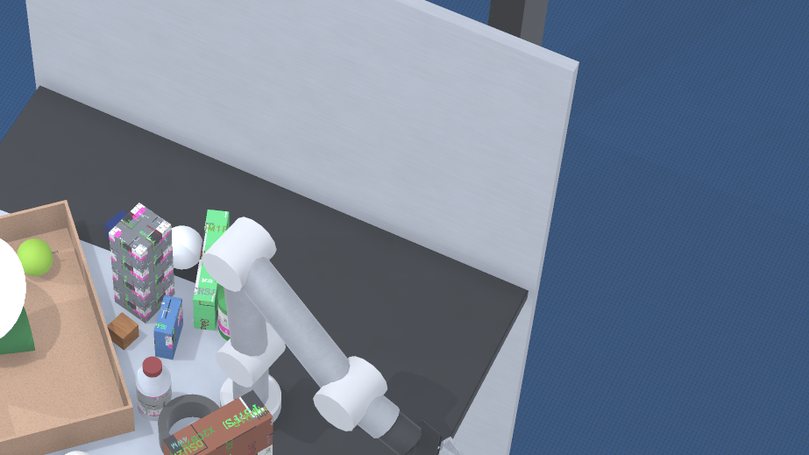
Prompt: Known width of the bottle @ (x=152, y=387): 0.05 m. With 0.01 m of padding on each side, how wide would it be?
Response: 0.07 m

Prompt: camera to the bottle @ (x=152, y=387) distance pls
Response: 3.67 m

